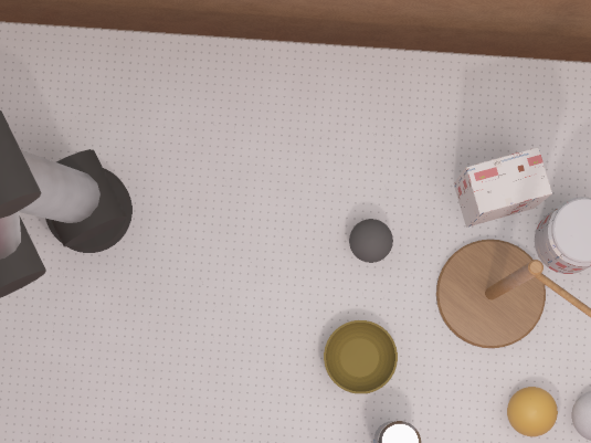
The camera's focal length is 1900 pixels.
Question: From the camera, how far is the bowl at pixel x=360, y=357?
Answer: 8.2 ft

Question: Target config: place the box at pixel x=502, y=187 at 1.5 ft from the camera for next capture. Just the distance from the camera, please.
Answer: 7.7 ft

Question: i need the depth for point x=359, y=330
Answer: 8.1 ft

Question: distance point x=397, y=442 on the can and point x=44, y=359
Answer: 1.6 ft

